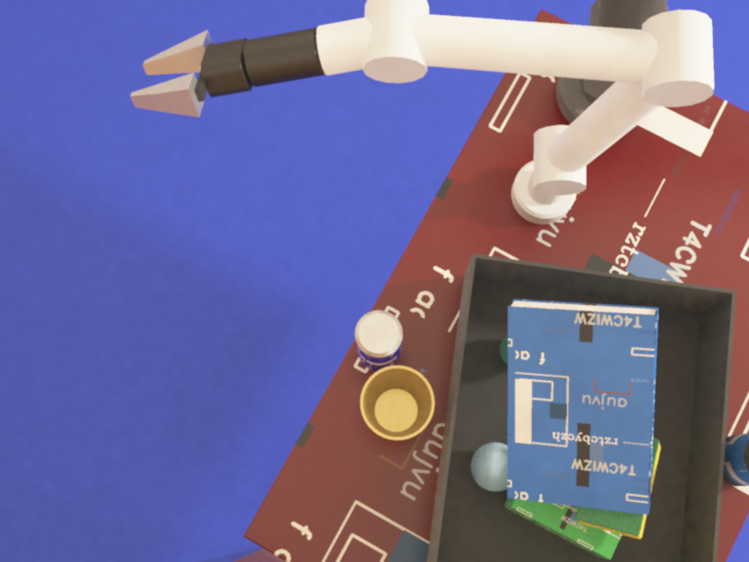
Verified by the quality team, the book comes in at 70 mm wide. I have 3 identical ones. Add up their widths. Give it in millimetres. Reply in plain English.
That comes to 210 mm.
